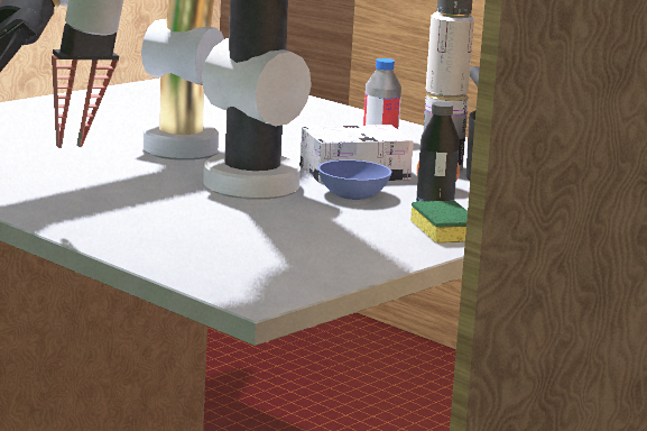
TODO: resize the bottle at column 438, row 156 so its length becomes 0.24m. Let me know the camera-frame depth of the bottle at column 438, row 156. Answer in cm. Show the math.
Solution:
Actual size ≈ 13.9 cm
Edge pixels: (435, 200), (442, 102)
Apparent size = √((442 - 435)² + (200 - 102)²) = 98 px
Focal length ≈ 1630 px
Distance from the camera = focal length × actual size / apparent size = 1630 × 13.9 / 98 = 231.2 cm
